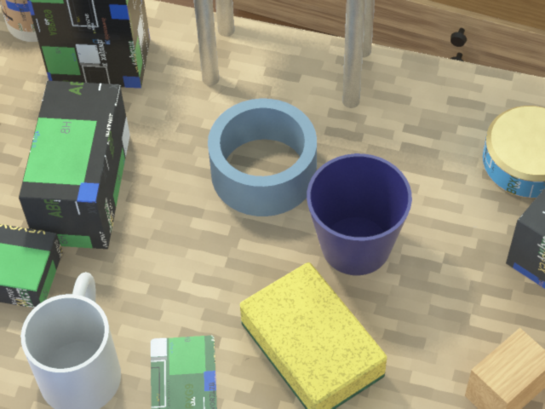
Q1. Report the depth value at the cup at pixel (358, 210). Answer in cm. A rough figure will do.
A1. 110

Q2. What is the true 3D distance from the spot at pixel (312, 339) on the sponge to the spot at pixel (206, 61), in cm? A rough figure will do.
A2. 31

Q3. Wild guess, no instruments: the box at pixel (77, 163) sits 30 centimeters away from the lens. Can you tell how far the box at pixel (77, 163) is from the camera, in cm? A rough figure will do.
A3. 106

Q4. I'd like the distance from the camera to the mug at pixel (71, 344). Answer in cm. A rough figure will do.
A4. 104

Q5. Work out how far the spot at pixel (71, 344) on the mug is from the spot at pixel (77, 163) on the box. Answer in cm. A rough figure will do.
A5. 15

